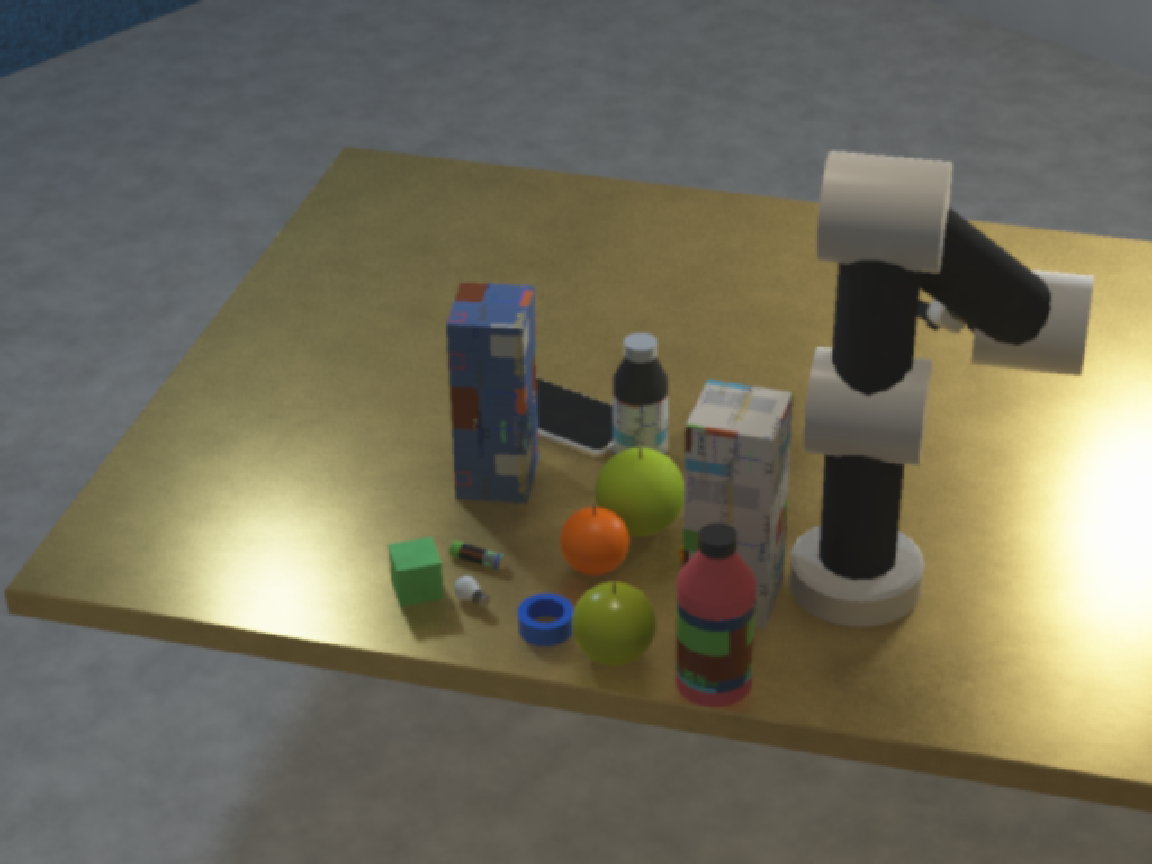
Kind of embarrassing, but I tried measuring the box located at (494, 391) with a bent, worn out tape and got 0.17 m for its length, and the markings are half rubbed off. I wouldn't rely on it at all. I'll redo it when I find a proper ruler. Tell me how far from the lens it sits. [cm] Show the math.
Physical size ≈ 20.1 cm
Endpoints: (490, 284), (495, 500)
Size in pixels = √((495 − 490)² + (500 − 284)²) = 216 px
Focal length ≈ 2260 px
Distance = focal length × physical size ÷ size in pixels = 2260 × 20.1 ÷ 216 = 210.3 cm
